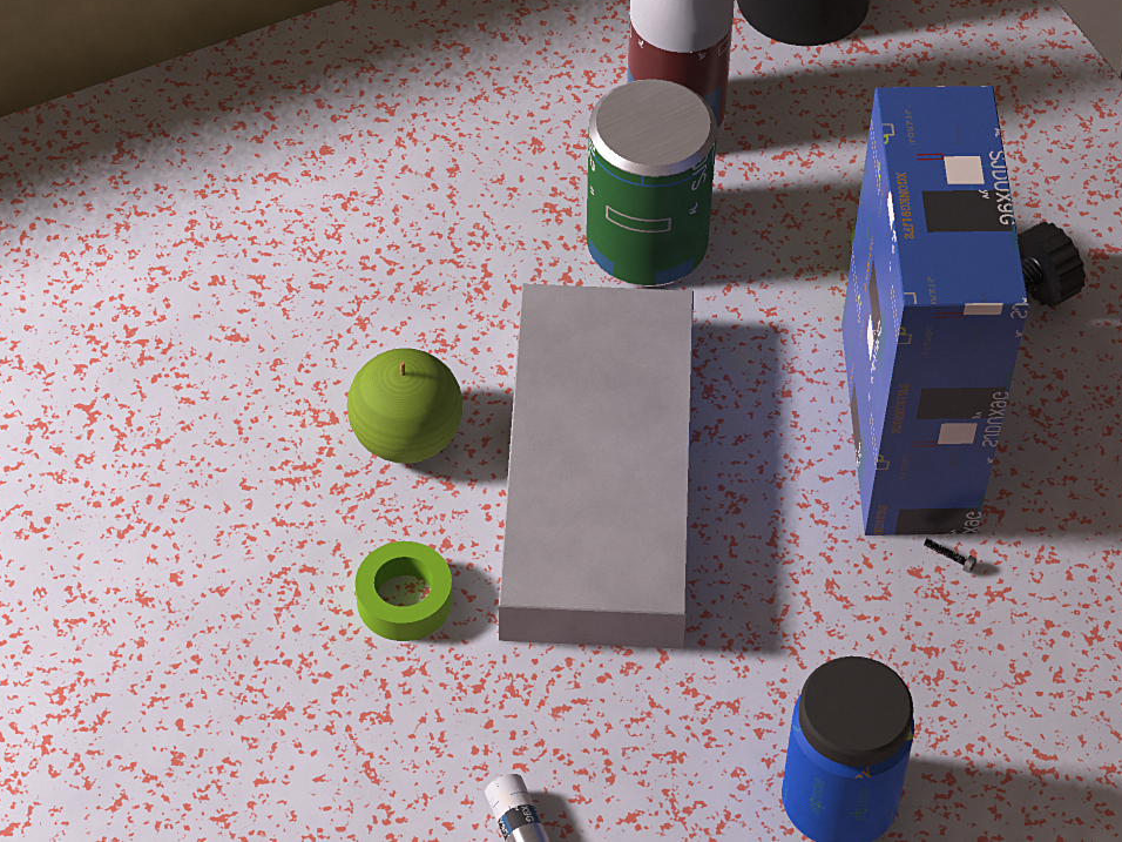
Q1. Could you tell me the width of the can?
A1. 0.07 m

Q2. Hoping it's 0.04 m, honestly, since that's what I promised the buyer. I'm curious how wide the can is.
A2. 0.07 m

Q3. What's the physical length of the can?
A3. 0.13 m

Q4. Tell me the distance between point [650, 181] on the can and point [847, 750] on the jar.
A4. 0.38 m

